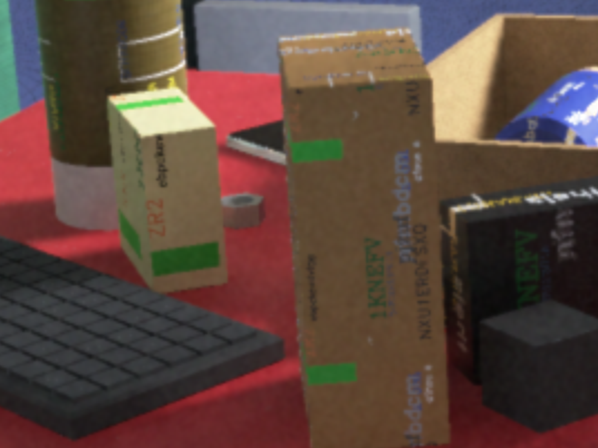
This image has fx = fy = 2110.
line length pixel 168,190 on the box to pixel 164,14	6 inches
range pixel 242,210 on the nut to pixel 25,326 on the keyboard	9 inches
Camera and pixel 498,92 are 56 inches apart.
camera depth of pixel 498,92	56 inches
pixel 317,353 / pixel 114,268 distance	12 inches
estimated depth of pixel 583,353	38 inches
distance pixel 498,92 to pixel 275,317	14 inches
